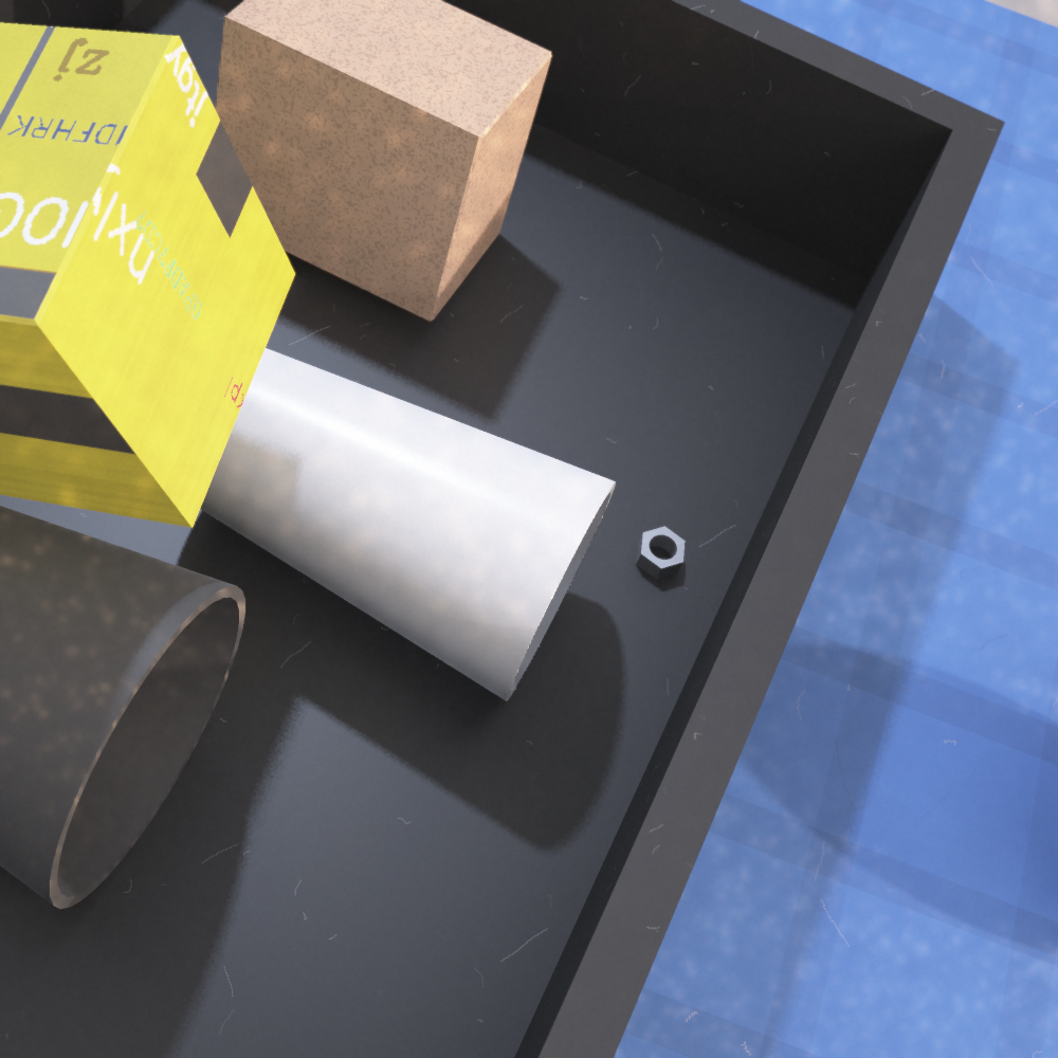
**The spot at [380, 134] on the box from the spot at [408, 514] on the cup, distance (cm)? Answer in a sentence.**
They're about 12.3 cm apart.

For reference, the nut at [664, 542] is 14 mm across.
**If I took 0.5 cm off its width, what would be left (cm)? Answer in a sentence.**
Going by the figure you gave, it's 0.9 cm.

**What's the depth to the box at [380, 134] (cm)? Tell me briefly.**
42.7 cm from the camera.

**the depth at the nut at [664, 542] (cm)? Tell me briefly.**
Depth: 44.7 cm.

